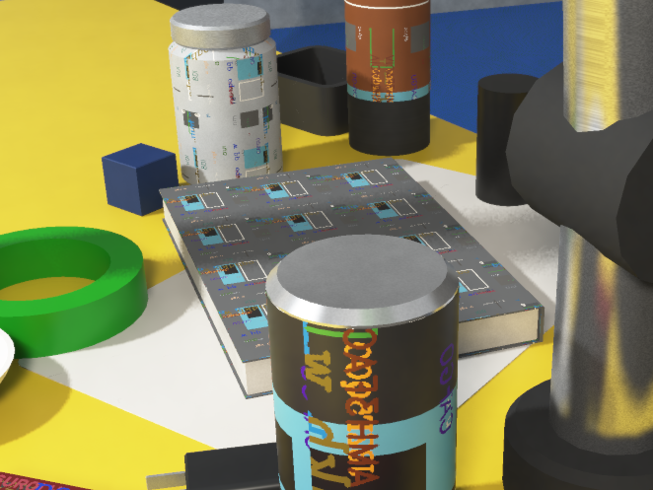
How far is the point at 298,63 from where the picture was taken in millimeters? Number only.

964

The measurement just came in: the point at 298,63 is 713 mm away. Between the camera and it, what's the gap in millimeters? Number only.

713

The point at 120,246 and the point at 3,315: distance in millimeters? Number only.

67

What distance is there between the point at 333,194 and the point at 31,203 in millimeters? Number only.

153

